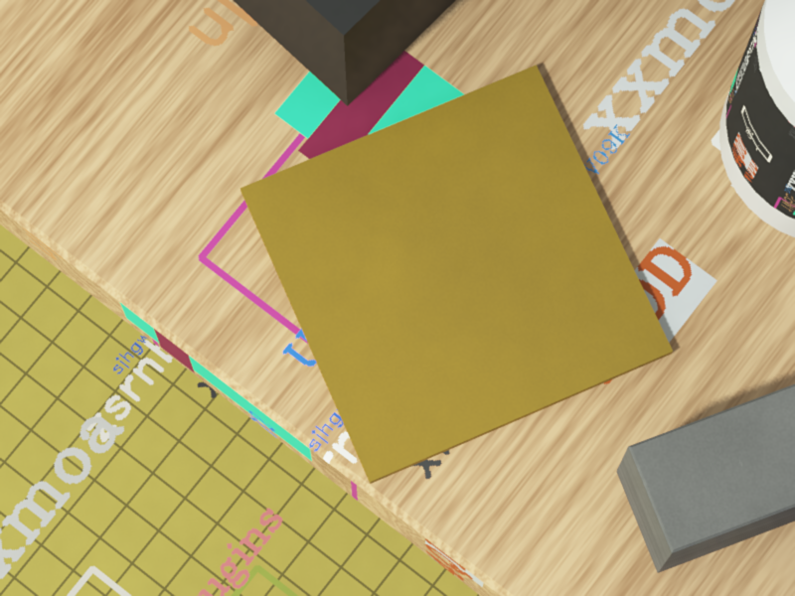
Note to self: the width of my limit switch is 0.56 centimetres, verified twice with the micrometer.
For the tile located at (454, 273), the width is 9 centimetres.
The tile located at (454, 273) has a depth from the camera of 70 centimetres.
